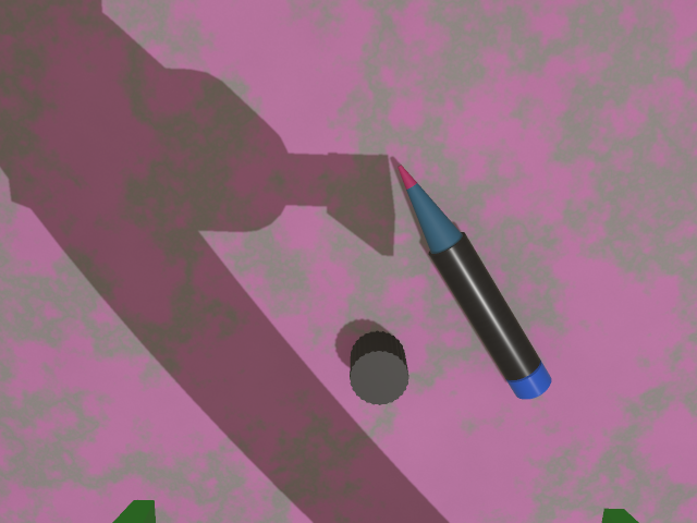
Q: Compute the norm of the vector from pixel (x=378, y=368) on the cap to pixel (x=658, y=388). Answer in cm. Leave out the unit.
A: 12.7
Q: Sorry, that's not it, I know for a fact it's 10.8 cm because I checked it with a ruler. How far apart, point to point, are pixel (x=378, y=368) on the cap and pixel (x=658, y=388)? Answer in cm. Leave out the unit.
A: 10.8
